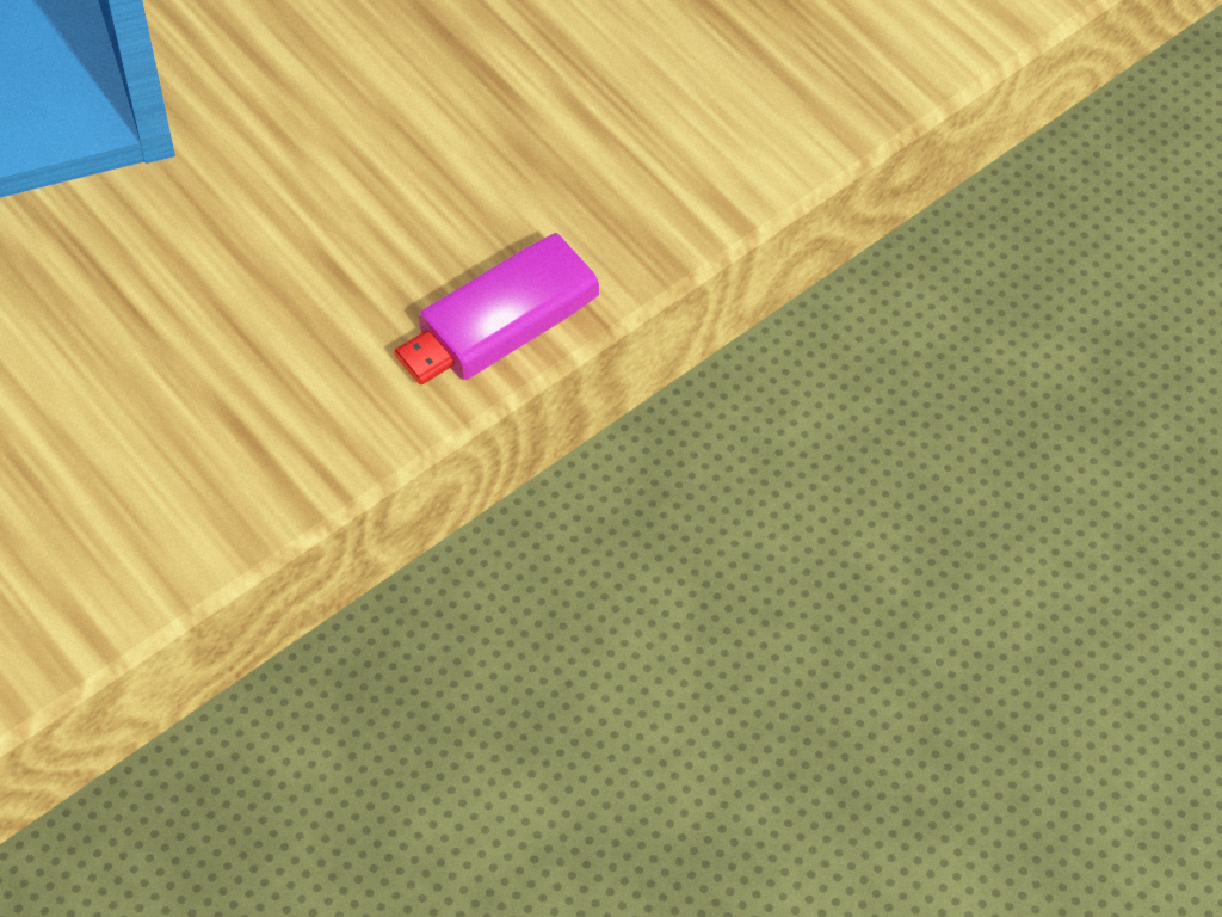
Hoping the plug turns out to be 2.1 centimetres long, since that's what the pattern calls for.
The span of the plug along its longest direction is 3.6 centimetres.
